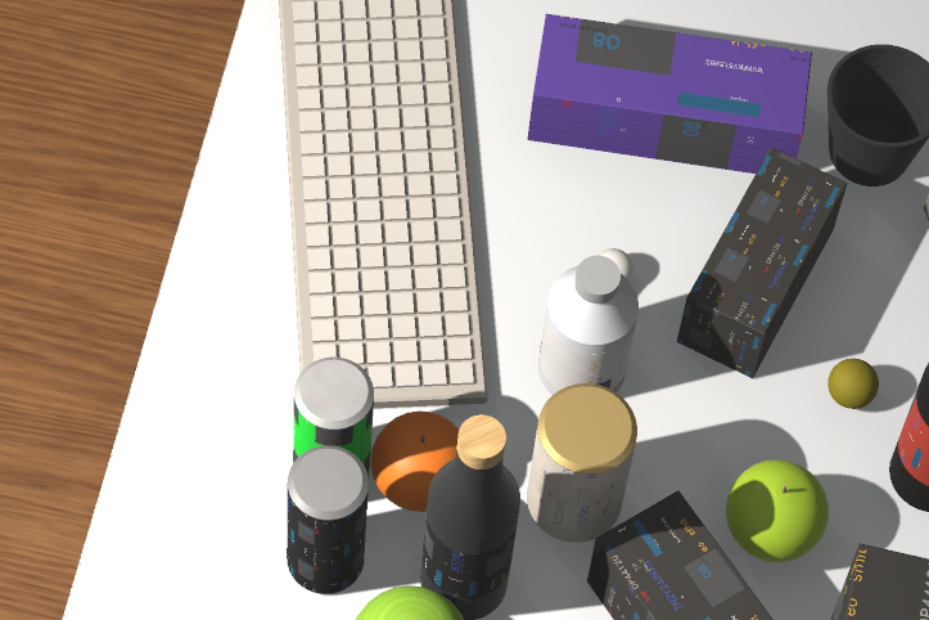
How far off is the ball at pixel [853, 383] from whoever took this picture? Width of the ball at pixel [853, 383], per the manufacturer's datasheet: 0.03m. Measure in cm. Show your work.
Physical span: about 3.0 cm (as stated)
Endpoints: (828, 383), (878, 383)
Span in the image = 878 - 828 = 50 px
Focal length: about 3420 px
Depth = focal length * physical span / span in the image = 3420 * 3.0 / 50 = 205.2 cm
